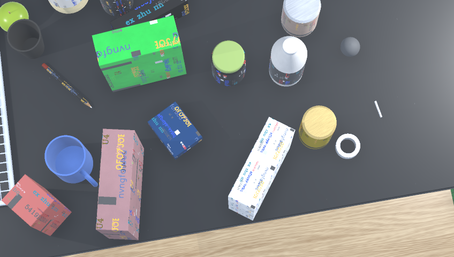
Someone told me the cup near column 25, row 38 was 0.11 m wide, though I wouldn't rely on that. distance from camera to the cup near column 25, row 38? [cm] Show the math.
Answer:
Physical size ~ 8.4 cm
Endpoints: (10, 26), (44, 49)
Size in pixels = sqrt((44 - 10)**2 + (49 - 26)**2) = 41 px
Focal length ~ 1060 px
Depth = focal length * physical size / size in pixels = 1060 * 8.4 / 41 = 217.2 cm
